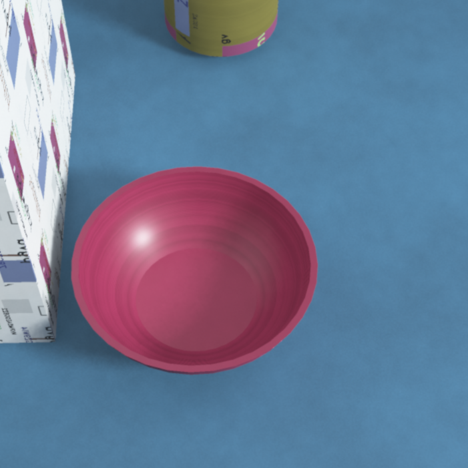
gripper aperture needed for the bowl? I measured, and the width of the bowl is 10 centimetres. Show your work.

True size = 10.0 cm (your figure)
Answer: 10.0 cm
